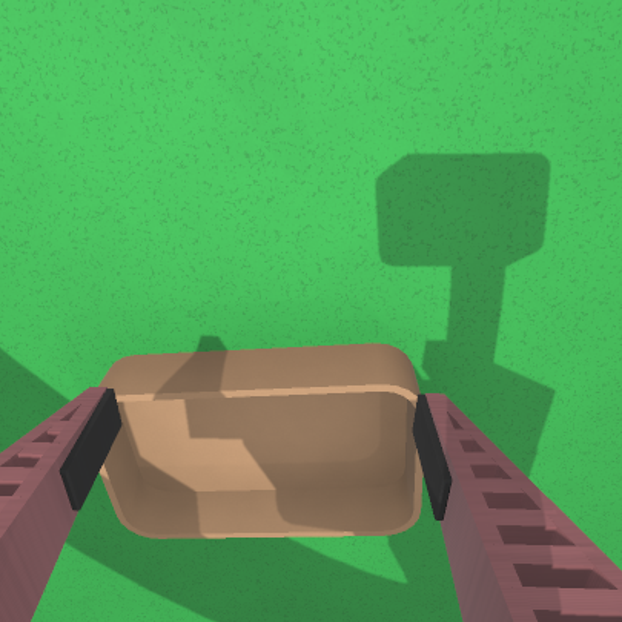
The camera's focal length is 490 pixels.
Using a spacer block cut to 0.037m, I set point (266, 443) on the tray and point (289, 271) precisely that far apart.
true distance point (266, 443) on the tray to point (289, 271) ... 0.037m
